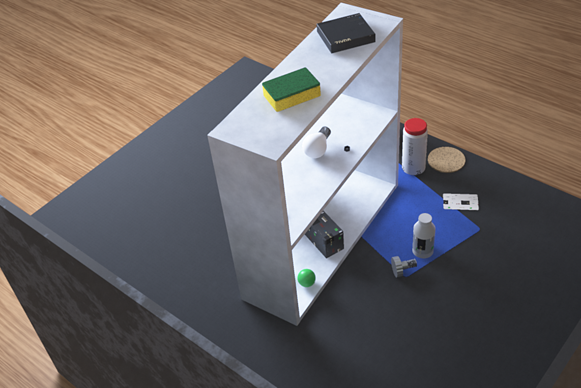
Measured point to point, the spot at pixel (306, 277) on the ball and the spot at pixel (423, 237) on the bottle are 0.29 meters apart.
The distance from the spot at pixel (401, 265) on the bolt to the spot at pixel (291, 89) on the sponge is 0.54 meters.
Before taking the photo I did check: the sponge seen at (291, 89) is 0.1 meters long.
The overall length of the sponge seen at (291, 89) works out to 0.1 meters.
